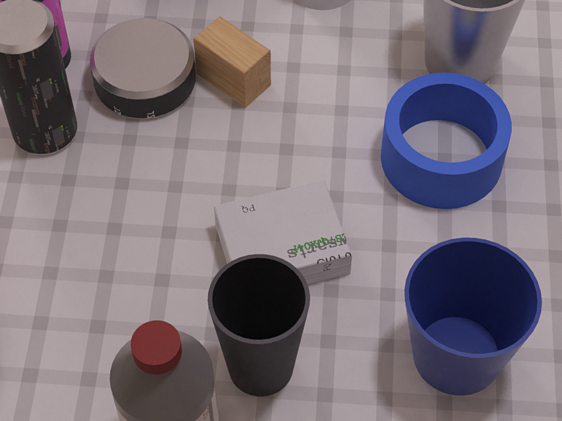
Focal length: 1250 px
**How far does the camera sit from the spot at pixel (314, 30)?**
107.9 cm.

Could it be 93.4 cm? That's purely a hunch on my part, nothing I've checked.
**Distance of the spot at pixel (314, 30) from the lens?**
The depth is 107.9 cm.

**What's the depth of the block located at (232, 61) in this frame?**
It's 100.1 cm away.

